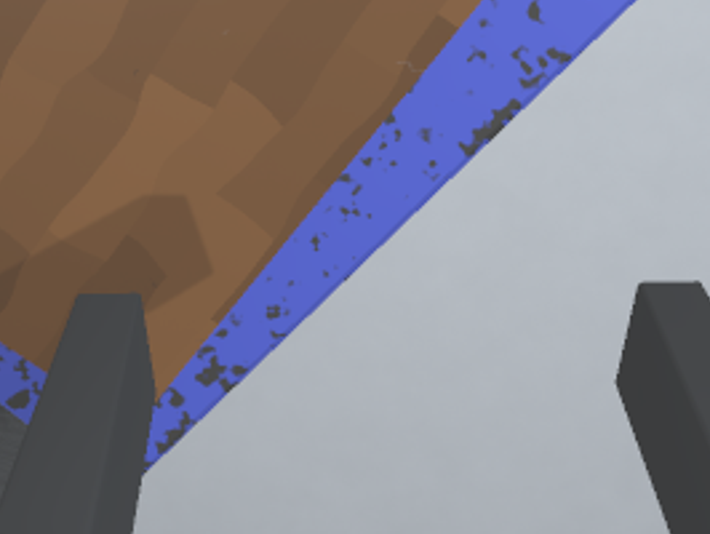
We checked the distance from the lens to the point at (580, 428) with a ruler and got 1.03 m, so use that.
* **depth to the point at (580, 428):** 1.03 m
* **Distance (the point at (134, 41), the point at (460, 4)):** 0.06 m
